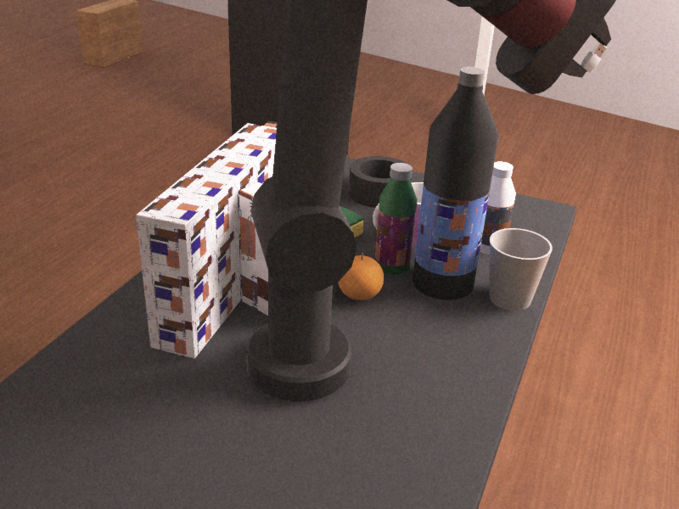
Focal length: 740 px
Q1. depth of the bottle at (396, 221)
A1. 1038 mm

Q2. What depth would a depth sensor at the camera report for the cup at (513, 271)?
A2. 978 mm

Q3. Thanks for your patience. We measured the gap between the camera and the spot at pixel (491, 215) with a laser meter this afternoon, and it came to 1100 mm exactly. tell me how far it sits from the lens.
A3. 1100 mm

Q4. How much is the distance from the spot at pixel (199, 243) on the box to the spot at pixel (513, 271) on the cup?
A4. 407 mm

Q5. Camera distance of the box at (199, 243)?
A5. 842 mm

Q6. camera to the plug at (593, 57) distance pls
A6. 762 mm

